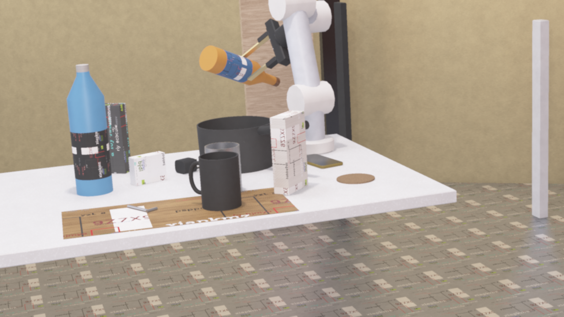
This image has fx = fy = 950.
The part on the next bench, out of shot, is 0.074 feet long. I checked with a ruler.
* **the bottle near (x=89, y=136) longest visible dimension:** 1 foot
